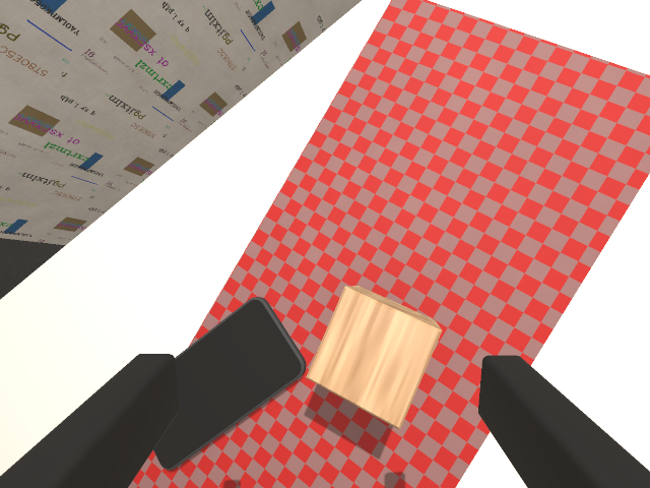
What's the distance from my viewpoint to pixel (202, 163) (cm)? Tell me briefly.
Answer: Depth: 31.5 cm.
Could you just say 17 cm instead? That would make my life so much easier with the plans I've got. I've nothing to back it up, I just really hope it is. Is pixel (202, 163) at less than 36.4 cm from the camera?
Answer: Yes.
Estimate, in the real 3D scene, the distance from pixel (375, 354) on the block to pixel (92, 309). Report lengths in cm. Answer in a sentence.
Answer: They're about 28.3 cm apart.
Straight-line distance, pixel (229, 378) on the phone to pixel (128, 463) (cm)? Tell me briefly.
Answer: 20.3 cm or so.
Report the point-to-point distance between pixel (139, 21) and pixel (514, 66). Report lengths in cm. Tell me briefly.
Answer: approx 47.7 cm
